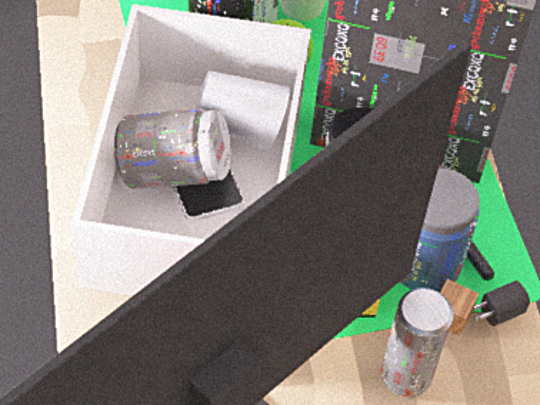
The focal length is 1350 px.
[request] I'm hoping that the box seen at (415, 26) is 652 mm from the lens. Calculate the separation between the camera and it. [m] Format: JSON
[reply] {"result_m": 1.363}
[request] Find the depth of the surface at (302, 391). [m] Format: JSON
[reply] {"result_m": 1.379}
